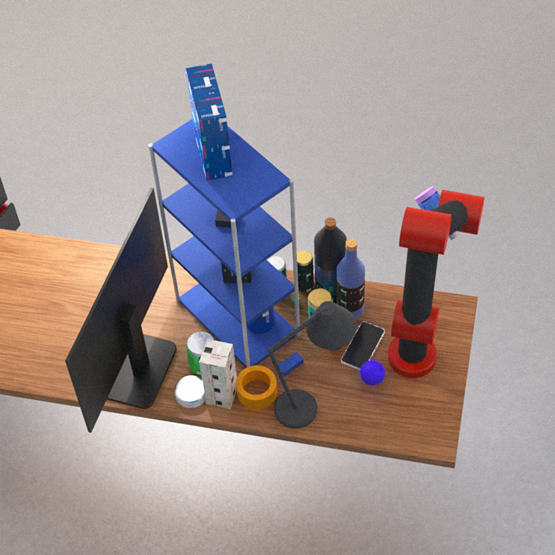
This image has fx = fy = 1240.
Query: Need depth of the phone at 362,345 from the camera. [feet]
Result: approx. 11.1ft
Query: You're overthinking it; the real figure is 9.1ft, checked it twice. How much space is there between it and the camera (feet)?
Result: 9.1ft
